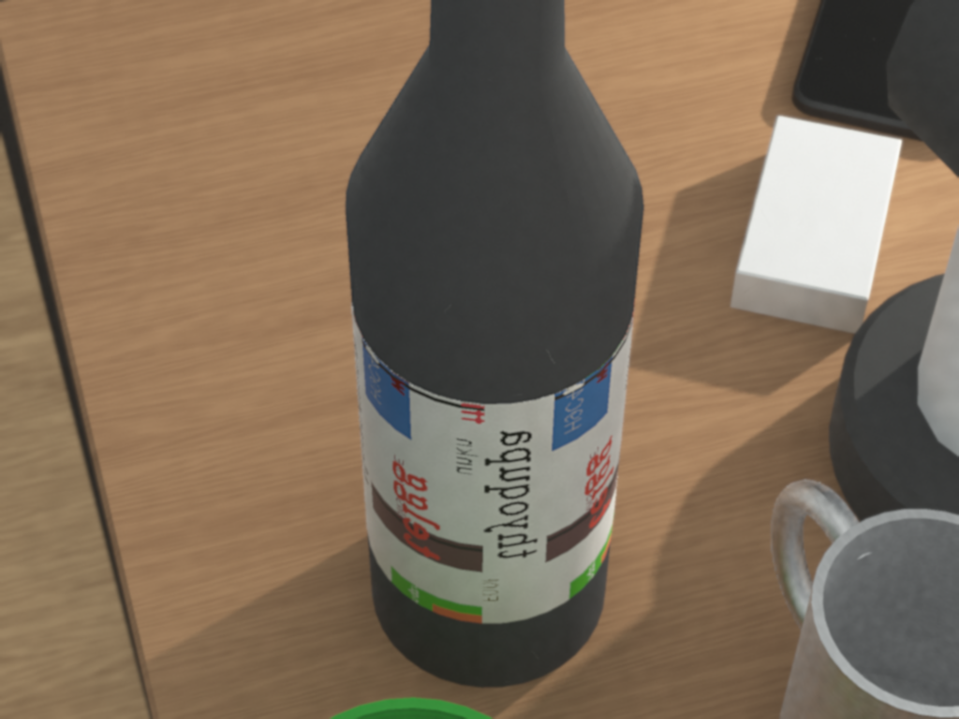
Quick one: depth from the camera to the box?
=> 74.4 centimeters from the camera.
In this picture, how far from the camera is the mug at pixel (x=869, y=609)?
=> Depth: 62 centimeters.
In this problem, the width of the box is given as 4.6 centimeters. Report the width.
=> 4.6 centimeters, going by the figure you gave.
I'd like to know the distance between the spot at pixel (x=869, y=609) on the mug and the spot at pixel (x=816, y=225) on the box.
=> It comes to 17.3 centimeters.
